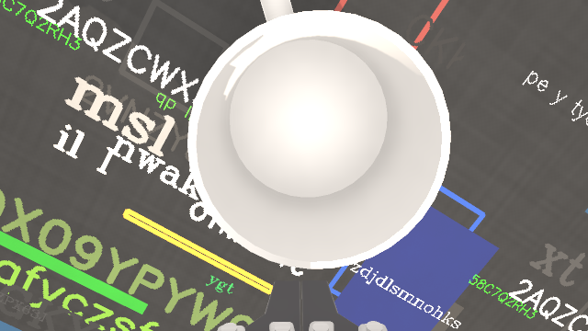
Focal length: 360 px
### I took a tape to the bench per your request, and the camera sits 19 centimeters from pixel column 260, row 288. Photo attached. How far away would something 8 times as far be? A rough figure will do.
152 centimeters.

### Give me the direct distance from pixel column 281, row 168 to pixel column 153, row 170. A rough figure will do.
~6 centimeters.

